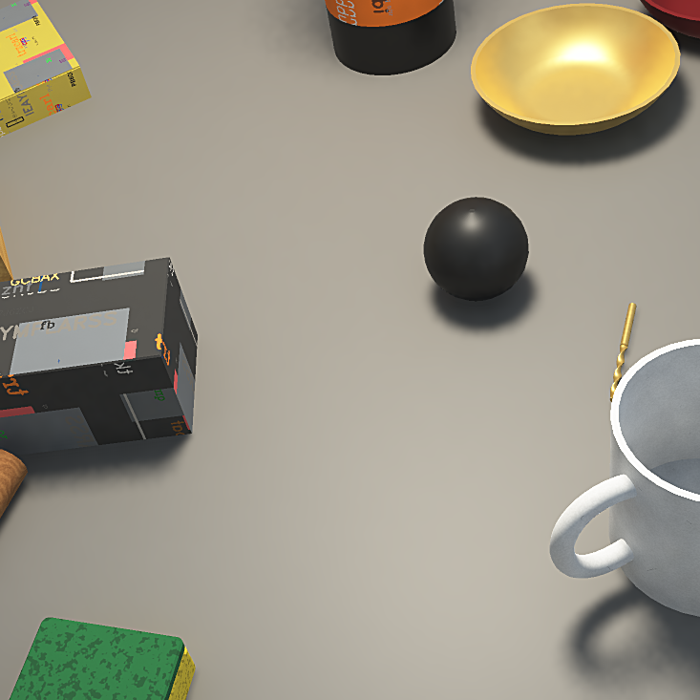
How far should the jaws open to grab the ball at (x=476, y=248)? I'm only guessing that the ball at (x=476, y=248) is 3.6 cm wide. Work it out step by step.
Depth ≈ 62.5 cm
Opposite edges: (424, 248), (528, 248)
Span in pixels = 528 − 424 = 104 px
Focal length ≈ 1170 px
True span = depth × span in pixels ÷ focal length = 62.5 × 104 ÷ 1170 = 5.6 cm
